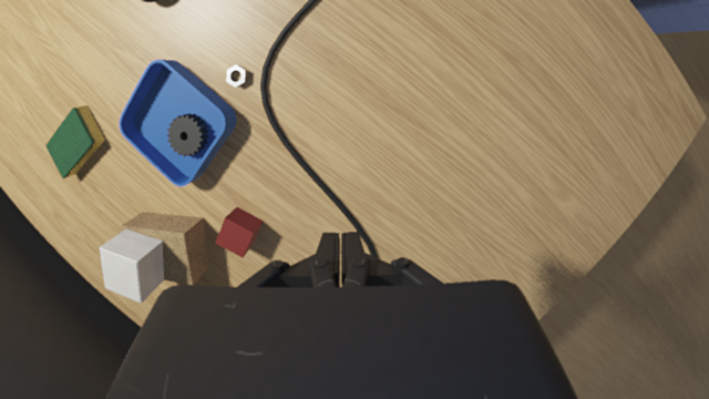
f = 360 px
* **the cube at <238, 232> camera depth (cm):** 35.8
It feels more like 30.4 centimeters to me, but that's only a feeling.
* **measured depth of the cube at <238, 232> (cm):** 35.8
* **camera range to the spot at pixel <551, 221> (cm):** 36.1
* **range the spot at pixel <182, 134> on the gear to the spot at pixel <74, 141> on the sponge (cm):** 16.1
